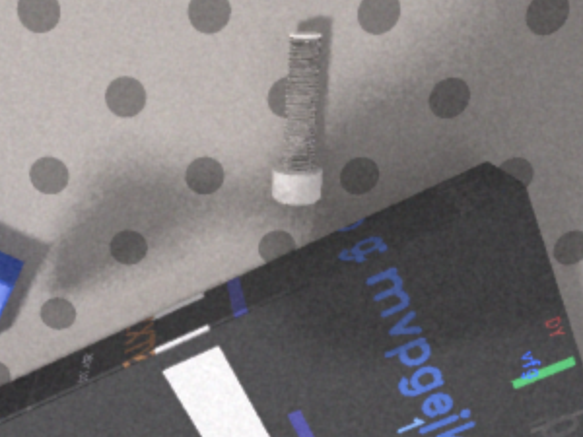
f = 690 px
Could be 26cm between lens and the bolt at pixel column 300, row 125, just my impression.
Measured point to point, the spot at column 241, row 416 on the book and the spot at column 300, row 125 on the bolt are 8cm apart.
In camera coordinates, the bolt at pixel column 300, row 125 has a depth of 17.6cm.
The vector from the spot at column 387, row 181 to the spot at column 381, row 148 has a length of 0.9cm.
